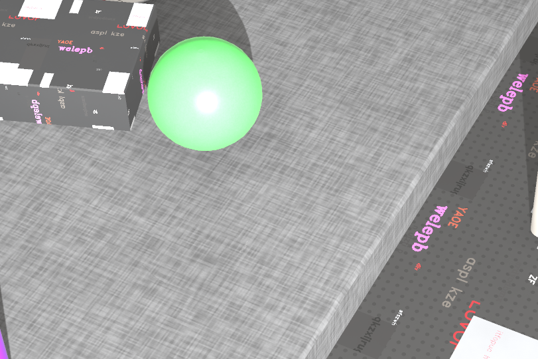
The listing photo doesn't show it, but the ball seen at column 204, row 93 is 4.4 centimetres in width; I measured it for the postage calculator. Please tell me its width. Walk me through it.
Real size ≈ 4.4 cm (given)
So the width is 4.4 cm.
